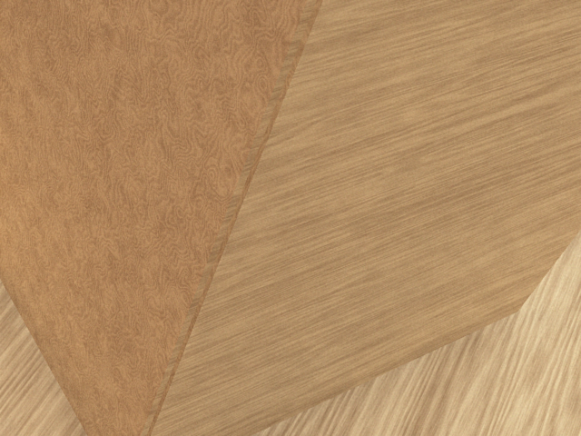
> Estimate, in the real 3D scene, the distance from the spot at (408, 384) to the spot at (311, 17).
~56.9 cm
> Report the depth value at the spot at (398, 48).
~61.6 cm
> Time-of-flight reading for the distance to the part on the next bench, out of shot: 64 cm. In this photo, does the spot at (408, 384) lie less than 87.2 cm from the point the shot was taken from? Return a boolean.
false
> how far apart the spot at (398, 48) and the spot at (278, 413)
~44.7 cm
